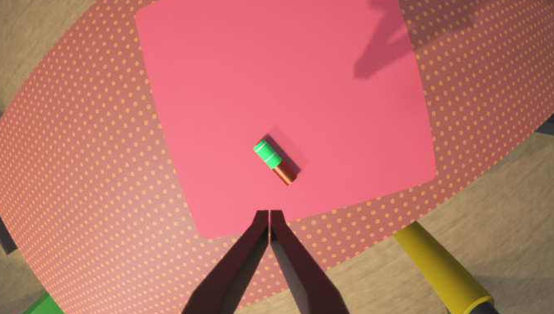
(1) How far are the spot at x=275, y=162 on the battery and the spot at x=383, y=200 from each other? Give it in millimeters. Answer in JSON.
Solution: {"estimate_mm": 164}
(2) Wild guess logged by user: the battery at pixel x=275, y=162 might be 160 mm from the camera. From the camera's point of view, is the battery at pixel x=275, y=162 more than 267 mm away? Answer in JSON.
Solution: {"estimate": true}
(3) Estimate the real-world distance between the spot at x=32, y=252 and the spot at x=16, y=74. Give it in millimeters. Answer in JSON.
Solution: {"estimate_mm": 1541}
